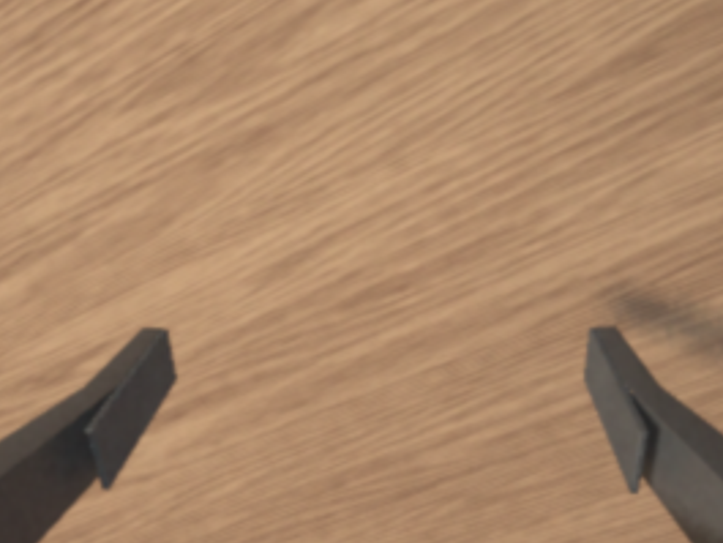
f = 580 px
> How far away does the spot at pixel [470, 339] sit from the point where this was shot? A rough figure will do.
25 cm, roughly.
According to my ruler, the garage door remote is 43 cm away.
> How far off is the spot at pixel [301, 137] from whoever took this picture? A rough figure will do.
Maybe 21 cm.
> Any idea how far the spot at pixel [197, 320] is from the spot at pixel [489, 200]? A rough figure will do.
Approximately 14 cm.
